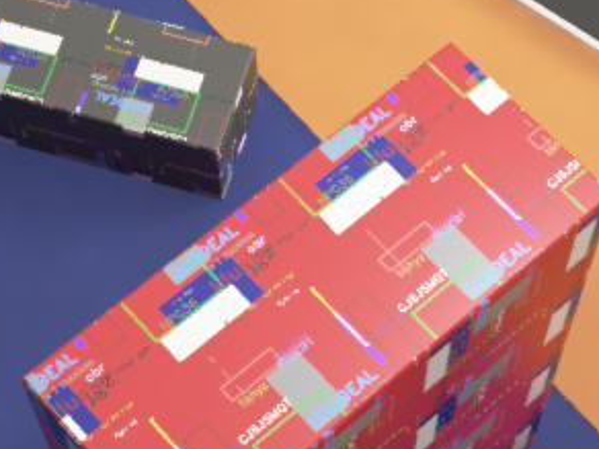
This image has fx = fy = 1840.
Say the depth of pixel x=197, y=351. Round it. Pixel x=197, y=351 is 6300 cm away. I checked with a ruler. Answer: Roughly 47 cm. The 6300 cm figure must have the wrong number or unit.
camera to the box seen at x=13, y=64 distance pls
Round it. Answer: 70 cm.
